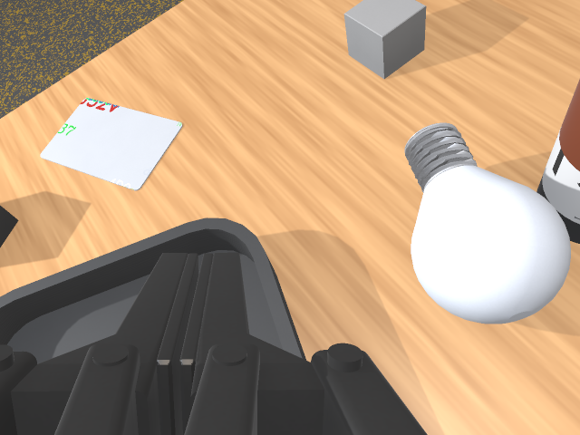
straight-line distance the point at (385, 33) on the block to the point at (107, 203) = 18.4 centimetres.
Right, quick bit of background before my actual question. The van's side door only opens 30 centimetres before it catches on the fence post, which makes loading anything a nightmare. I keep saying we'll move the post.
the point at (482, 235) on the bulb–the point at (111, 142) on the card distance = 23.3 centimetres.
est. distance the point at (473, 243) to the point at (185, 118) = 20.2 centimetres.
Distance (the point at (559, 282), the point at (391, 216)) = 8.6 centimetres.
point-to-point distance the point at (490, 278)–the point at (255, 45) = 23 centimetres.
